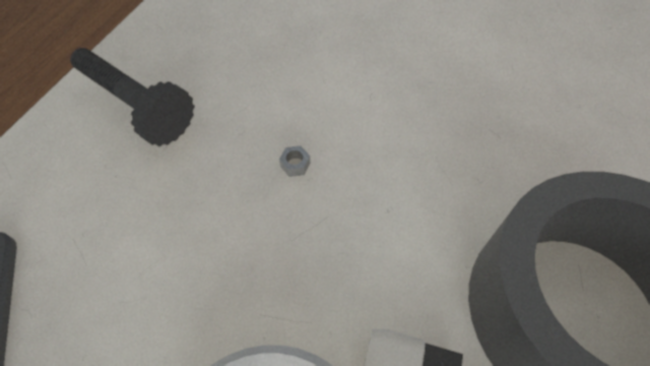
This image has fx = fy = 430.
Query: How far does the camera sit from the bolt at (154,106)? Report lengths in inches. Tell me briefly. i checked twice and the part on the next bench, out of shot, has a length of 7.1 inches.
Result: 9.6 inches or so.
